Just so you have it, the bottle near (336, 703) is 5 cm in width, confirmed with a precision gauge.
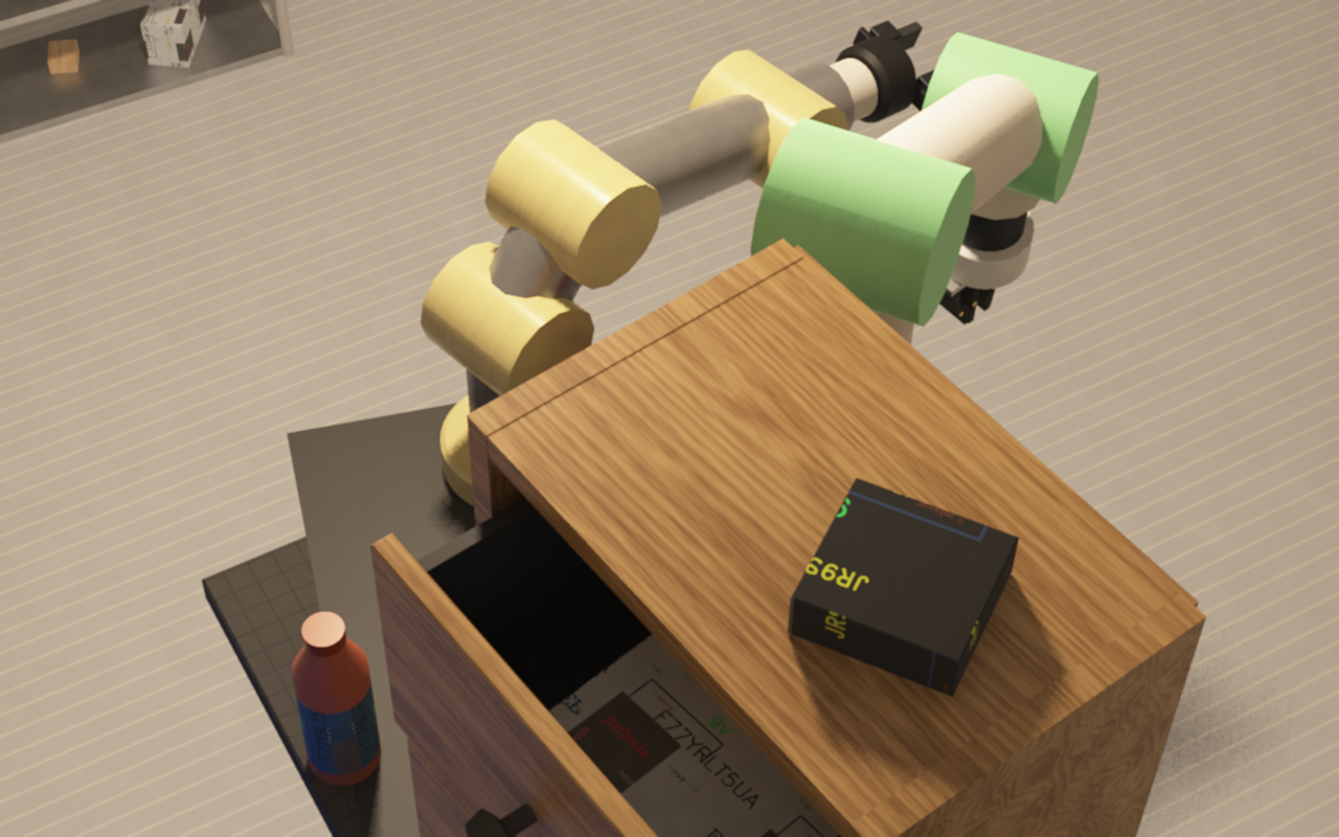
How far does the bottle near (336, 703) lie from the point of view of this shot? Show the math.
Actual size = 5.0 cm (as stated)
Endpoints: (297, 705), (371, 691)
Size in pixels = sqrt((371 - 297)^2 + (705 - 691)^2) = 75 px
Focal length: about 2350 px
Distance = focal length * actual size / size in pixels = 2350 * 5.0 / 75 = 156.7 cm
